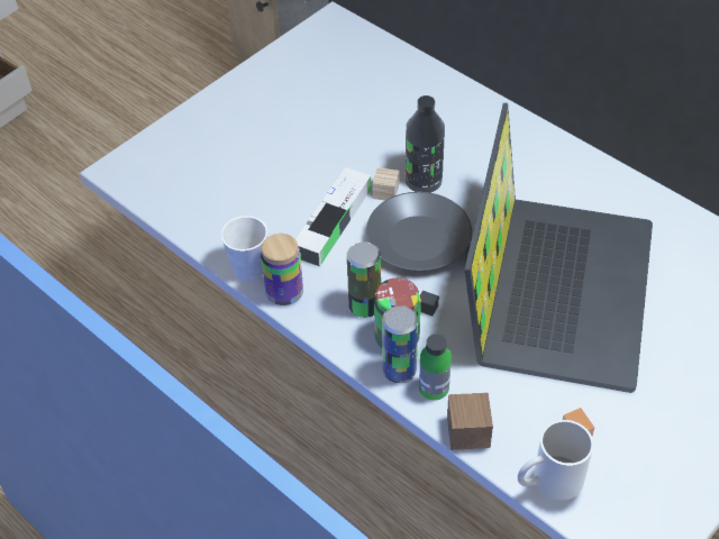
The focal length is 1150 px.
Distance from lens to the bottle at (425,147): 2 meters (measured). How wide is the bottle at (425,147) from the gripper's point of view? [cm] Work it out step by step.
Depth ≈ 200.0 cm (as stated)
Opposite edges: (406, 144), (443, 144)
Apparent size = 443 - 406 = 37 px
Physical size = depth * apparent size / focal length = 200.0 * 37 / 1150 = 6.4 cm
